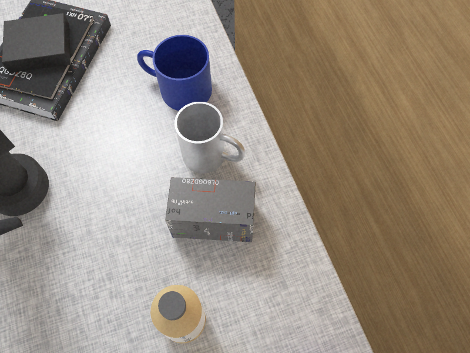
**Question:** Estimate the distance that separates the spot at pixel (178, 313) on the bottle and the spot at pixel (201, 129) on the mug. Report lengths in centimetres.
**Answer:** 30.5 centimeters

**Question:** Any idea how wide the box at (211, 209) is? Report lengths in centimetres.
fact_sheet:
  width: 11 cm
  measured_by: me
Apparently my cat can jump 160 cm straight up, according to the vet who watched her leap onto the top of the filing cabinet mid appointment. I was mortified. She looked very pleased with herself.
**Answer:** 11 centimeters

